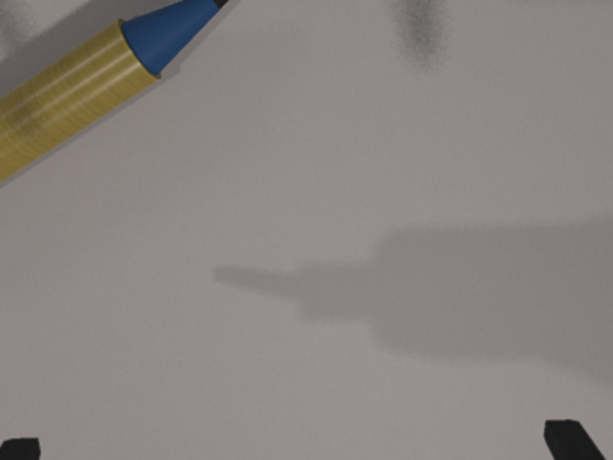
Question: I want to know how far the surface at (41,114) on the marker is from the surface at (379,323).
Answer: 116 mm

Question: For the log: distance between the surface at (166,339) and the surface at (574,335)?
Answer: 128 mm

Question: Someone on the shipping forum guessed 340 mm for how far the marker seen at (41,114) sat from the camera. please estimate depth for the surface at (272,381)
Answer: 237 mm

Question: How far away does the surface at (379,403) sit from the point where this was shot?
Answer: 241 mm

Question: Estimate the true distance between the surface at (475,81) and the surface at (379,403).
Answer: 107 mm

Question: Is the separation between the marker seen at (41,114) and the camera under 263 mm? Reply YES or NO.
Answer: YES

